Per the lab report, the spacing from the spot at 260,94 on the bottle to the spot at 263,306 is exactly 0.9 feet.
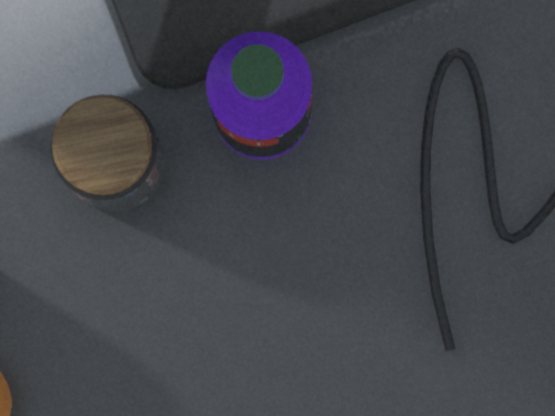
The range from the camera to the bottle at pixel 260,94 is 5.8 feet.
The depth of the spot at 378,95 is 6.6 feet.
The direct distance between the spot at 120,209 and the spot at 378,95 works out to 0.8 feet.
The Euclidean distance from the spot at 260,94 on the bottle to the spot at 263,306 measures 0.9 feet.
